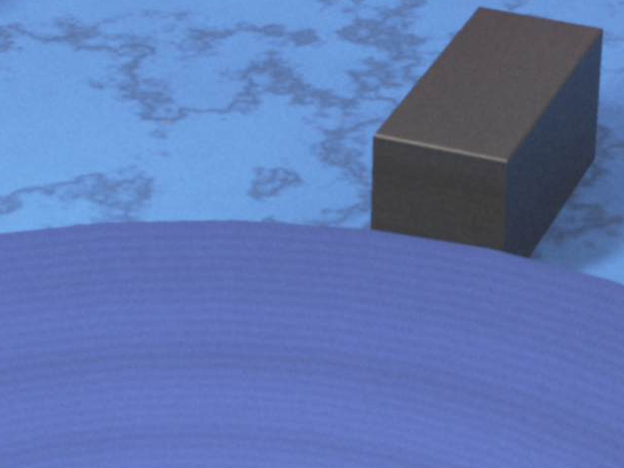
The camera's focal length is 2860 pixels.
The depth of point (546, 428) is 44cm.
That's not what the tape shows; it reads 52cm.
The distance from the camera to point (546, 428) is 52cm.
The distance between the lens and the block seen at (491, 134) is 57cm.
